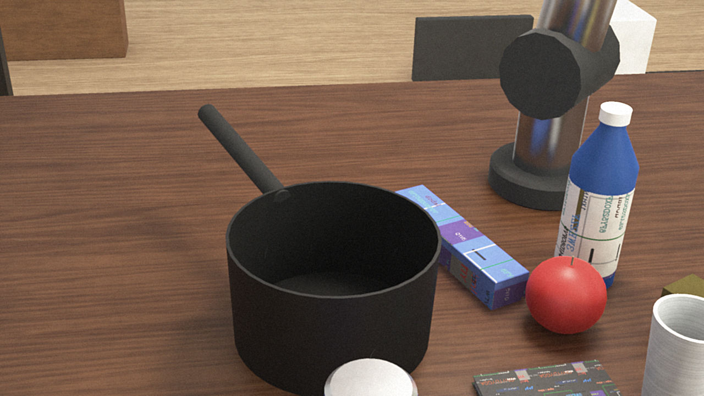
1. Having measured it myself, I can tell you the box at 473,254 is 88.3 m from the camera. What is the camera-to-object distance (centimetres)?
That 88.3 m doesn't fit this picture. I'd estimate 88.3cm.
